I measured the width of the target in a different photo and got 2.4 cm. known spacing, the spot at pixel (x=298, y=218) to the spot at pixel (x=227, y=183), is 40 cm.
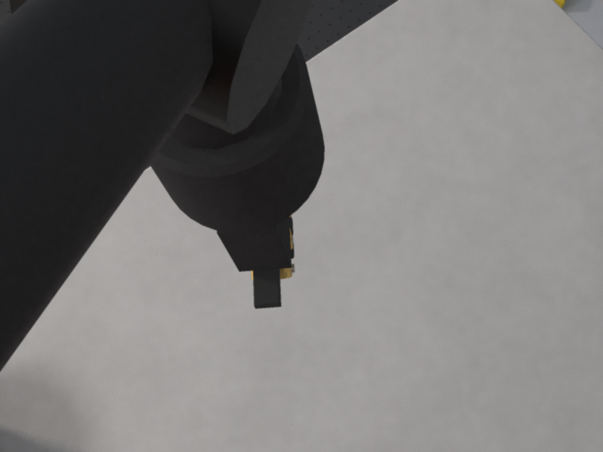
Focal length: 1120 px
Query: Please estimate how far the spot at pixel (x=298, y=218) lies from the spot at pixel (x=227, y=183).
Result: 40 cm
